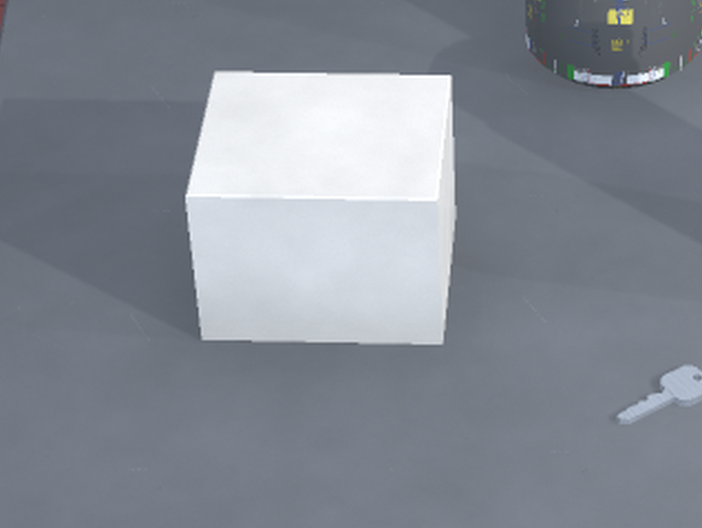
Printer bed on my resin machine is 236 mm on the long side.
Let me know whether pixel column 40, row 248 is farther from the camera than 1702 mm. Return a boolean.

False

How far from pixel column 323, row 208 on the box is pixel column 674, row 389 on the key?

~164 mm.

